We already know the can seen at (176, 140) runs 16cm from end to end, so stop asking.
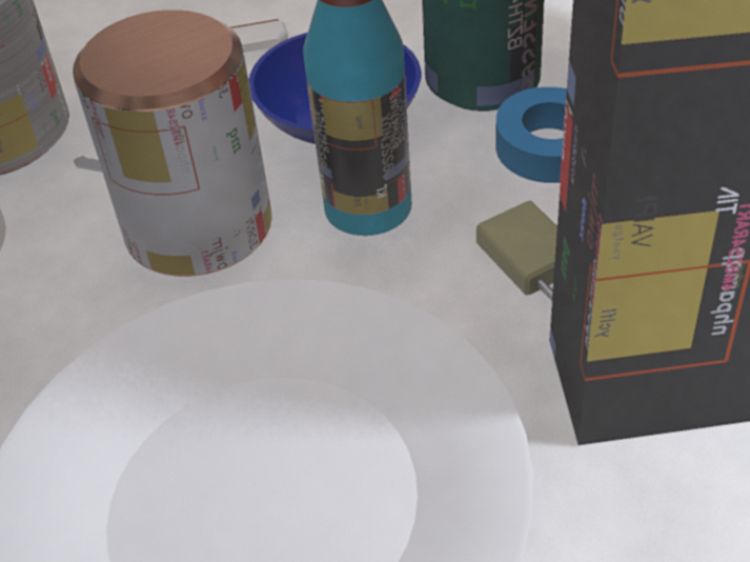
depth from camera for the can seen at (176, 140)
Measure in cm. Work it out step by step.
Physical span ≈ 16.0 cm (given)
Endpoints: (143, 12), (220, 269)
Apparent span = √((220 − 143)² + (269 − 12)²) = 268 px
Focal length ≈ 1080 px
Distance from the camera = focal length × physical span ÷ apparent span = 1080 × 16.0 ÷ 268 = 64.5 cm
